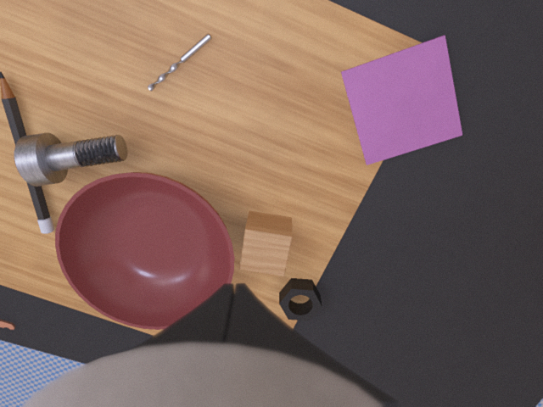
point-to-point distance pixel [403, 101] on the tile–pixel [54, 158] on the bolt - 25.4 cm
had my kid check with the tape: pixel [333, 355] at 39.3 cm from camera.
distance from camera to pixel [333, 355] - 39.3 cm
